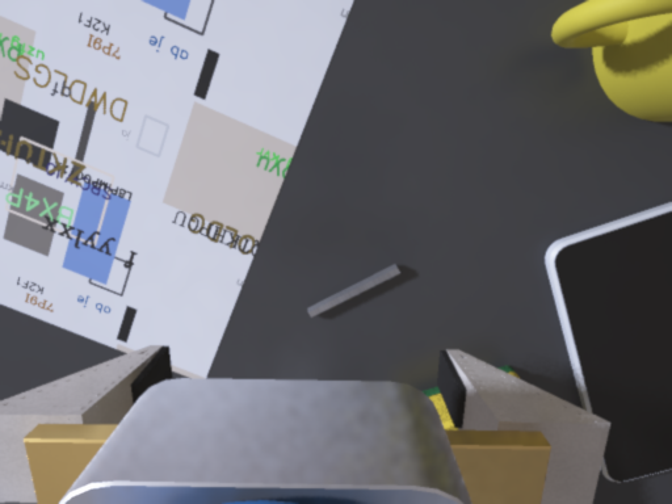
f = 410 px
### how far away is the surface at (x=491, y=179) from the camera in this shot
~8.3 in.

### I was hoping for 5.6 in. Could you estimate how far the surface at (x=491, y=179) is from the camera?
~8.3 in.

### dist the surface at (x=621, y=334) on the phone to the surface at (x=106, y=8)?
~12.2 in.

